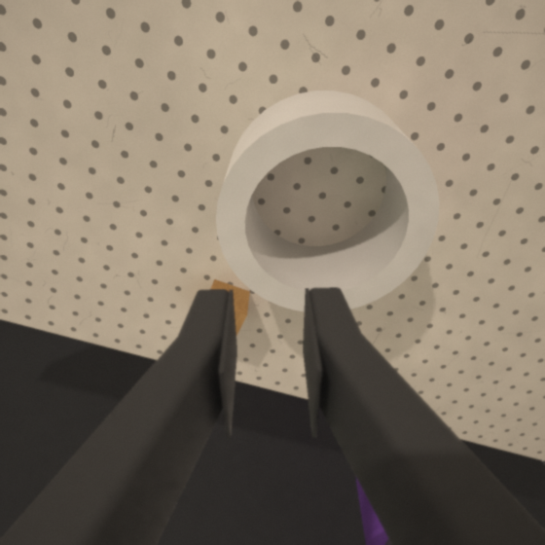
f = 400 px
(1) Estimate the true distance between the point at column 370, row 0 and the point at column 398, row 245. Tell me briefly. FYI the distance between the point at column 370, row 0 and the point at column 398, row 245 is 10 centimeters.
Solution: Using the given value, 10 centimeters.
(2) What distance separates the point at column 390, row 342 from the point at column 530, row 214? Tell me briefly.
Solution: It comes to 11 centimeters.
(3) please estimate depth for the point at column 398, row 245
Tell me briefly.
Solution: 18 centimeters.
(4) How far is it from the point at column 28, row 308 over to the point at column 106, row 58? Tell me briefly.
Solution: Straight line: 16 centimeters.
